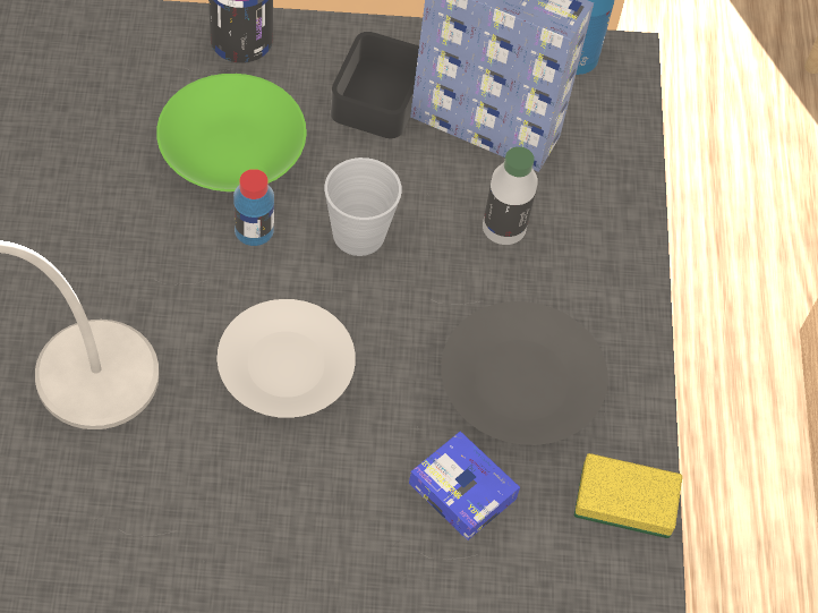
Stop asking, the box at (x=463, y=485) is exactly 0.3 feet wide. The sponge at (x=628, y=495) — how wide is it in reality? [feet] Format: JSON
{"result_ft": 0.2}
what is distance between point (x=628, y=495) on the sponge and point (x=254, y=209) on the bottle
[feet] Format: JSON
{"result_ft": 1.7}
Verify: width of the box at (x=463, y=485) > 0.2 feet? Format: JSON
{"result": true}
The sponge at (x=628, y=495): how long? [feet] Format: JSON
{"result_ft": 0.3}
